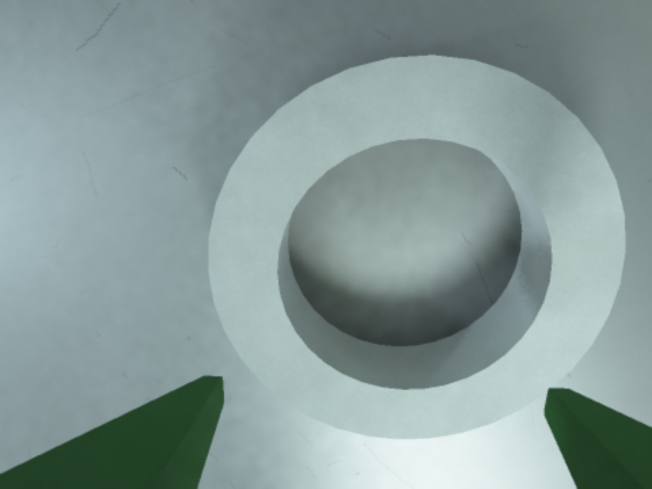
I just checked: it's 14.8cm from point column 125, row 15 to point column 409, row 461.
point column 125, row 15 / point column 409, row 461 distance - 14.8cm
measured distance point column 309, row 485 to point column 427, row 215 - 9.9cm
